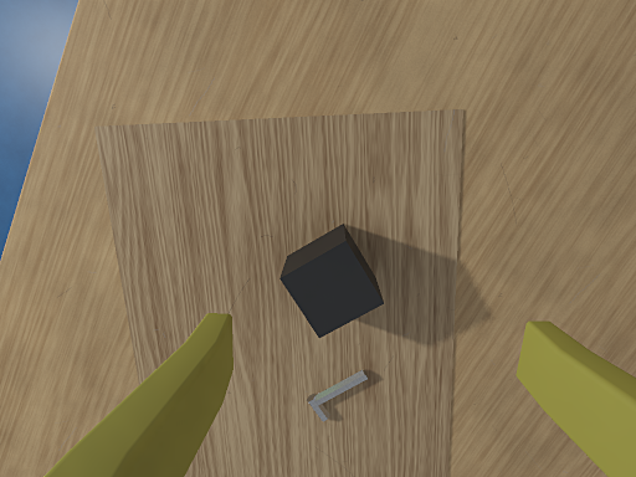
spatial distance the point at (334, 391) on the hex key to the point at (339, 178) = 16 cm
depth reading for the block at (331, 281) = 24.9 cm
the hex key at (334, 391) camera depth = 31.3 cm
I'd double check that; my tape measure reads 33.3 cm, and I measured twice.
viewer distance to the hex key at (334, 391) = 33.3 cm
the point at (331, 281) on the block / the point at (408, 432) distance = 17.5 cm
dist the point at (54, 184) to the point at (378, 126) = 24 cm
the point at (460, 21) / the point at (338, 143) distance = 11.1 cm
